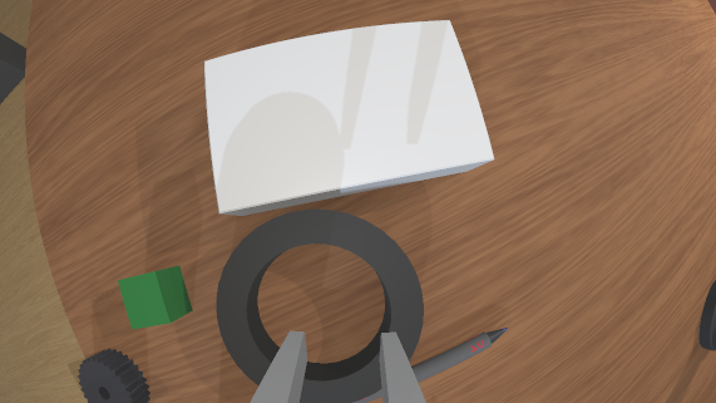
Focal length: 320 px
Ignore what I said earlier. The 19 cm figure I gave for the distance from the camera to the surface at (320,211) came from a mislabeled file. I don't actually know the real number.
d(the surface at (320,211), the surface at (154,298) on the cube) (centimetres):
10.5
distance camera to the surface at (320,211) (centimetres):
16
